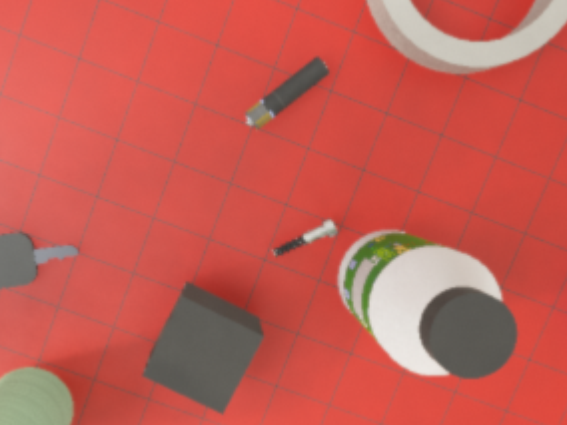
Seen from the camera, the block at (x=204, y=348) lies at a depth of 30.6 centimetres.
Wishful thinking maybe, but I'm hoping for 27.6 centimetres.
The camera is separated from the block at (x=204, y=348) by 30.6 centimetres.
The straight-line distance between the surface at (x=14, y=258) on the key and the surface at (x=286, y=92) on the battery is 15.4 centimetres.
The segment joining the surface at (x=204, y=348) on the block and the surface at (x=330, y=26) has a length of 16.4 centimetres.
